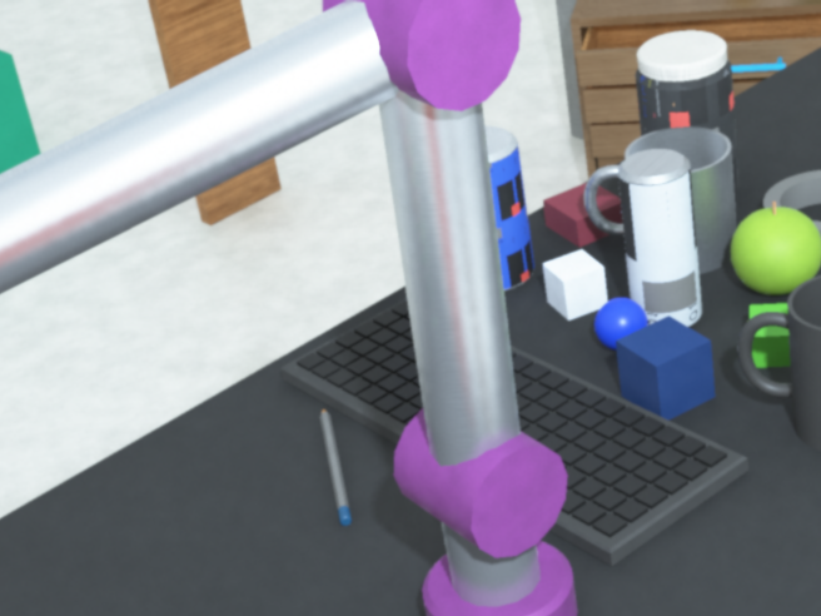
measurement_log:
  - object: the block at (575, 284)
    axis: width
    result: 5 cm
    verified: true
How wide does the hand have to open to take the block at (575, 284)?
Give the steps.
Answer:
Physical size = 5.0 cm (your figure)
There's nothing to calculate: the width is 5.0 cm.
